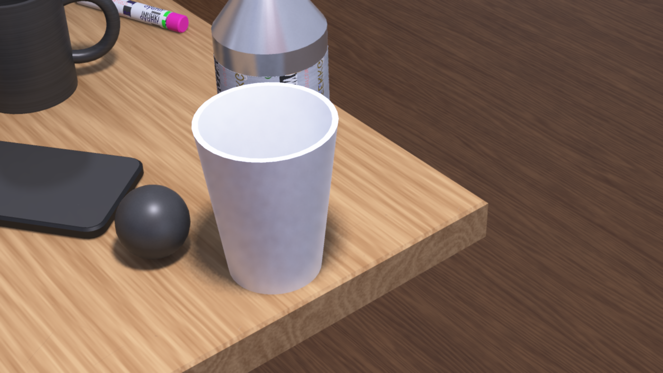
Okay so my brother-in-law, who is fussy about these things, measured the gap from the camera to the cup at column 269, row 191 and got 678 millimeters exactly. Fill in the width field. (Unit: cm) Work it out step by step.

Depth = 67.8 cm (given)
Endpoints: (211, 203), (332, 171)
Size in pixels = sqrt((332 - 211)^2 + (203 - 171)^2) = 125 px
Focal length: about 1100 px
True size = depth * size in pixels / focal length = 67.8 * 125 / 1100 = 7.7 cm
